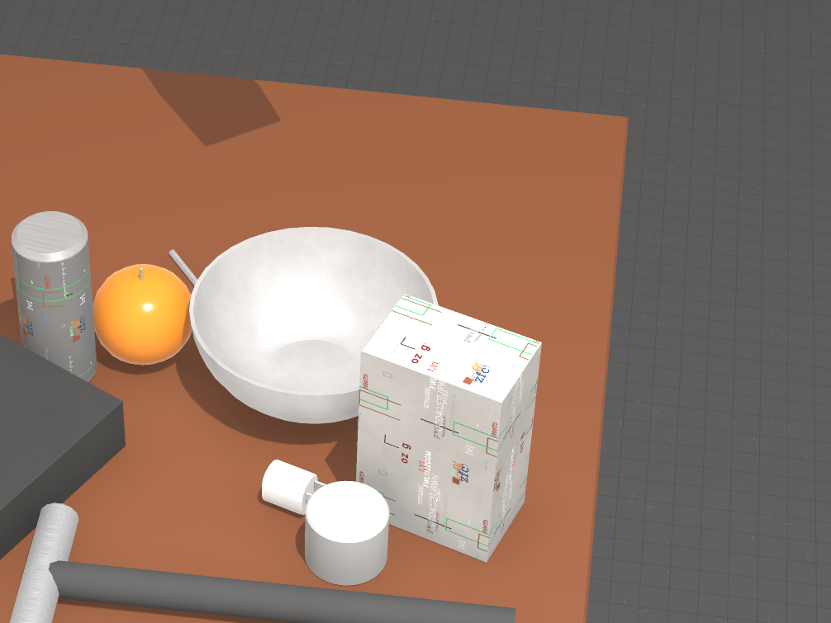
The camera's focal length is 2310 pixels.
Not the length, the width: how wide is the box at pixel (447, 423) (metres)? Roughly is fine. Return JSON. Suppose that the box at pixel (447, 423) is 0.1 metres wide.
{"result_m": 0.1}
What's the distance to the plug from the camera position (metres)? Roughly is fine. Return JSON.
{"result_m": 1.4}
